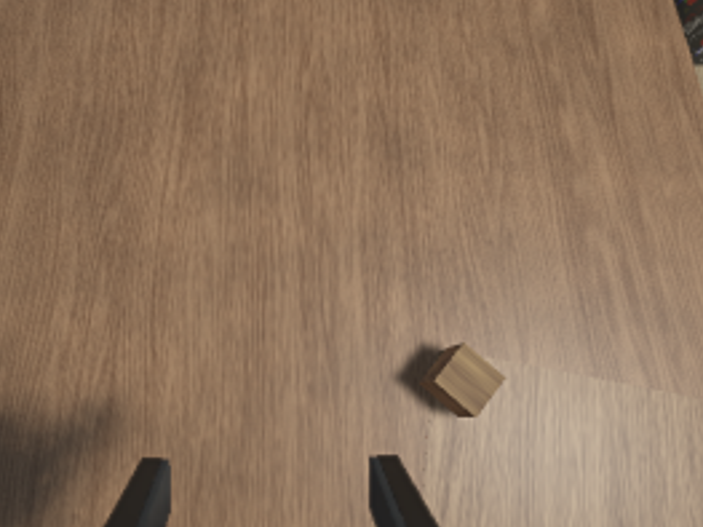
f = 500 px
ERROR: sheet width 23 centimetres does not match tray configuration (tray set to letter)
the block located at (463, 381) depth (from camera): 32 centimetres
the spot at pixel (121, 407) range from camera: 31 centimetres
